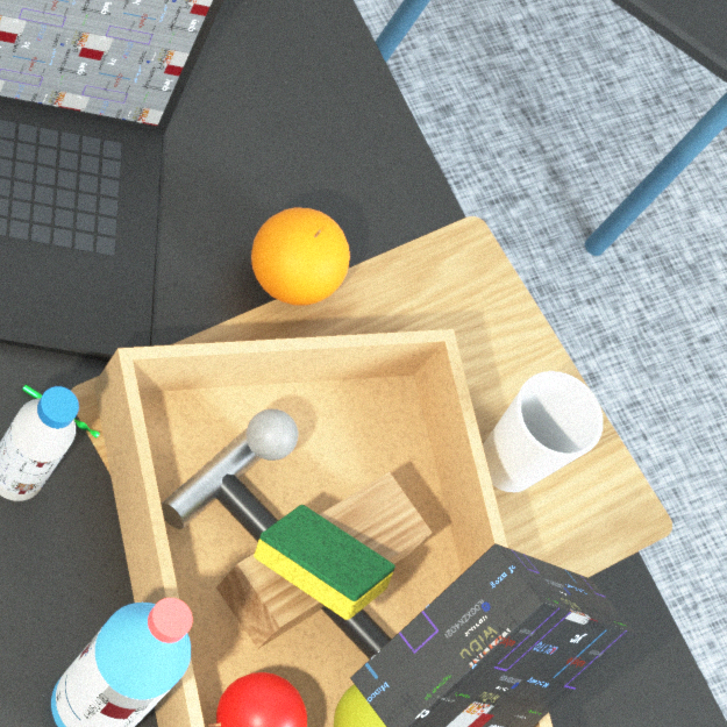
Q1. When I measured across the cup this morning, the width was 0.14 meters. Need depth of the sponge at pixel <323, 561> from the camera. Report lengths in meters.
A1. 2.79 meters.

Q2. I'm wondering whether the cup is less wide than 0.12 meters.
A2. No.

